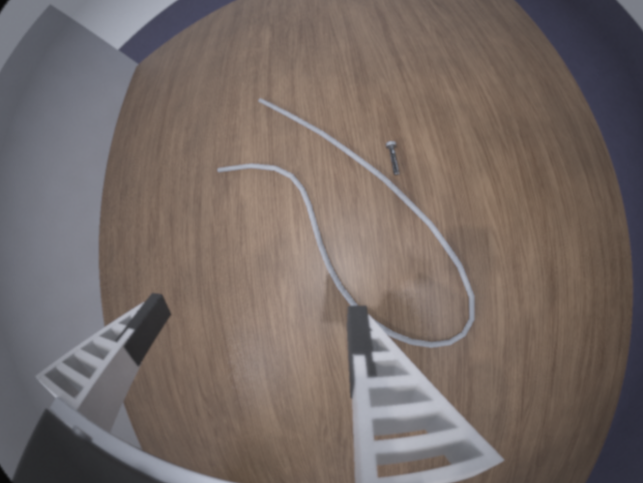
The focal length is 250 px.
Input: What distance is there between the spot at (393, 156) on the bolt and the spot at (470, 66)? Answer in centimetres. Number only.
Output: 17.6
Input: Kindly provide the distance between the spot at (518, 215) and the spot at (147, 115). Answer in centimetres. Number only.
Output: 63.1
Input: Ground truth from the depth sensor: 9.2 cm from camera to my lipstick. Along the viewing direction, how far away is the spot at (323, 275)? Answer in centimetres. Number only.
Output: 24.7
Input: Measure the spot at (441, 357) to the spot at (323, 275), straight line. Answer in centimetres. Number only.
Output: 14.6
